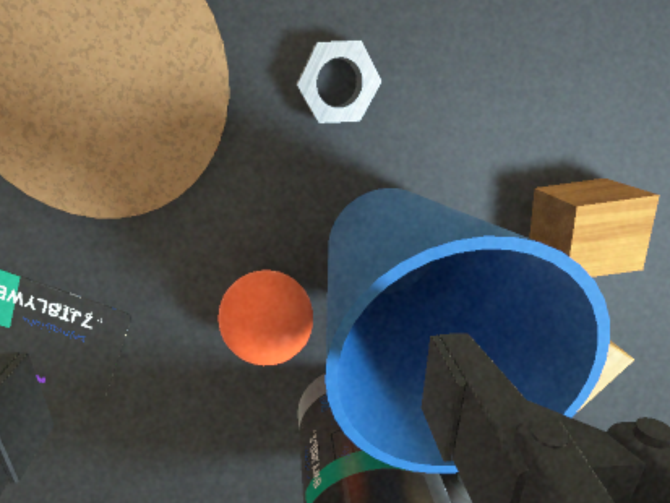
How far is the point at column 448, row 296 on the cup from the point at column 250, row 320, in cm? 8 centimeters.
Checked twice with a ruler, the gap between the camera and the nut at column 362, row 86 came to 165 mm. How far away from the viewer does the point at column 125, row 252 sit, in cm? 18.8 centimeters.
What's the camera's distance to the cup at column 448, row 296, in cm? 18.5 centimeters.
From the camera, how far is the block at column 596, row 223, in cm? 17.7 centimeters.
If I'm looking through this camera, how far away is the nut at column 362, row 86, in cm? 16.5 centimeters.
